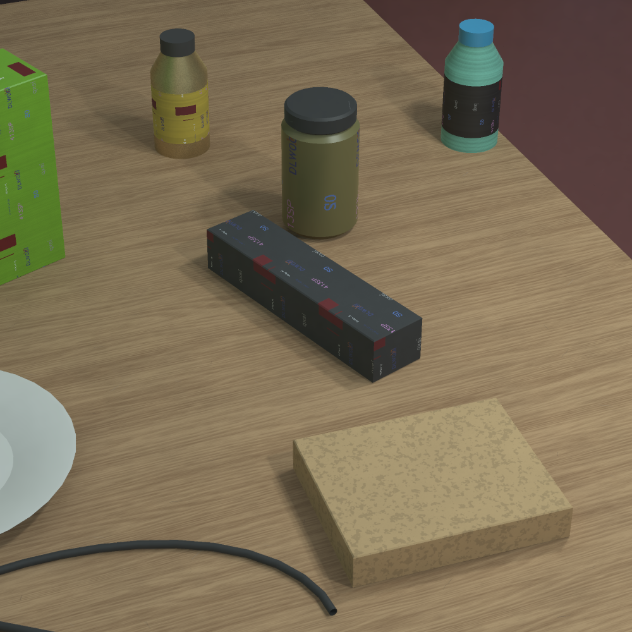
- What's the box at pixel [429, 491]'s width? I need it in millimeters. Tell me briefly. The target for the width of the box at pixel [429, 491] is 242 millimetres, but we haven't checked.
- Just about 150 mm.
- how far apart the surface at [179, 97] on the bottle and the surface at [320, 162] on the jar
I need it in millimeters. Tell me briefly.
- About 185 mm apart.
